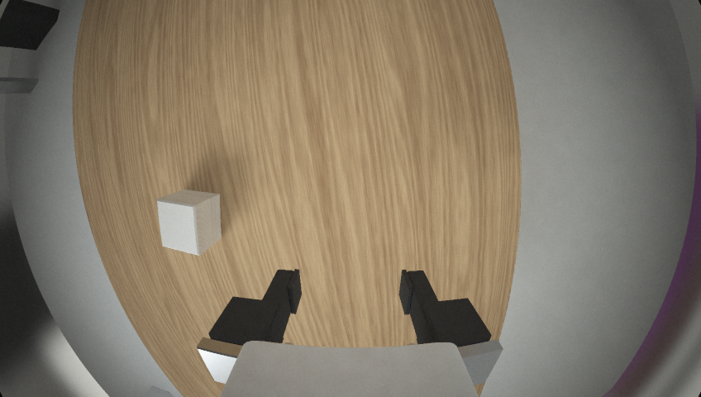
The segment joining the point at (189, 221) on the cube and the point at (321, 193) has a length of 10.4 cm.
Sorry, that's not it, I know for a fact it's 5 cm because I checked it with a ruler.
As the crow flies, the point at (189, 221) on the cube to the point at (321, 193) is 5 cm.
